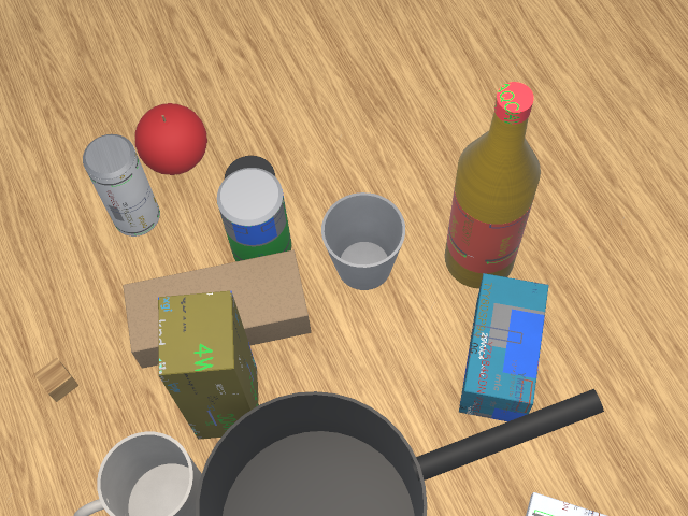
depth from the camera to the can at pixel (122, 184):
38.7 inches
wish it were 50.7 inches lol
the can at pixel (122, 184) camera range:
38.7 inches
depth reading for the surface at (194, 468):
34.3 inches
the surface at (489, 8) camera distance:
47.7 inches
